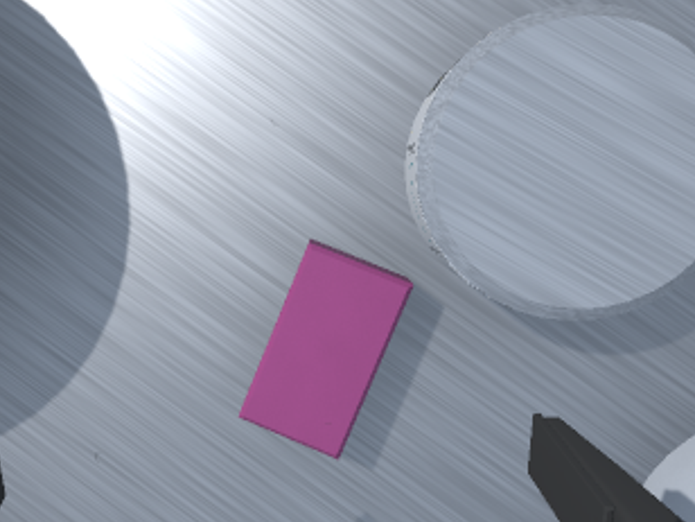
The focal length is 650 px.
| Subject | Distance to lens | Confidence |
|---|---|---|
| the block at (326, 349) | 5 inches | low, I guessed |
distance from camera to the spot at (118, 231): 8.4 inches.
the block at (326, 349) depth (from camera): 7.9 inches.
